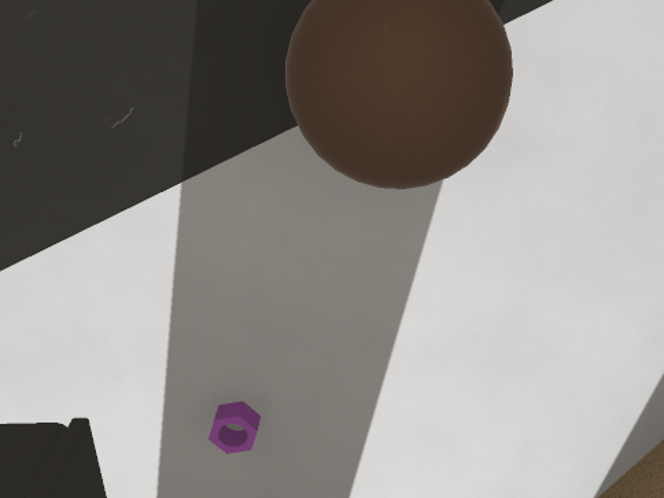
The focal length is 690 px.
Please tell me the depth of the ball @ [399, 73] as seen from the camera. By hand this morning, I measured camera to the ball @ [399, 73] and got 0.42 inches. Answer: Roughly 5.7 inches. The 0.42 inches figure must have the wrong number or unit.
